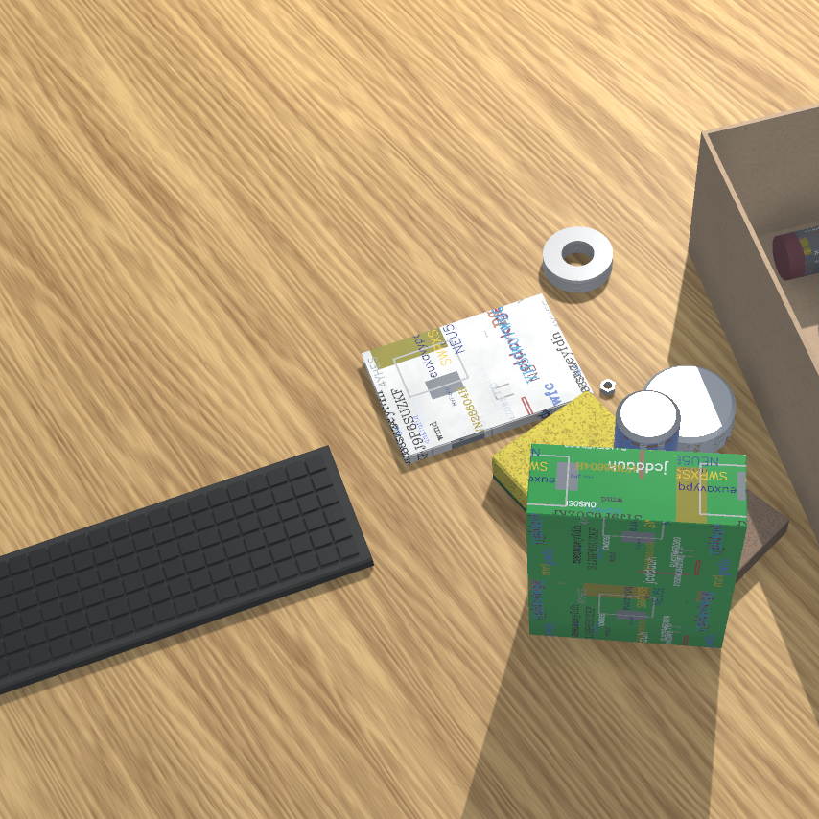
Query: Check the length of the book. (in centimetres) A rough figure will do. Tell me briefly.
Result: close to 19cm
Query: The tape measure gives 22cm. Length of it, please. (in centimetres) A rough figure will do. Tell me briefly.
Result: From what you told me, 22cm.
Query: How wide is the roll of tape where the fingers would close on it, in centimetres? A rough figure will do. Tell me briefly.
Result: 8cm wide.
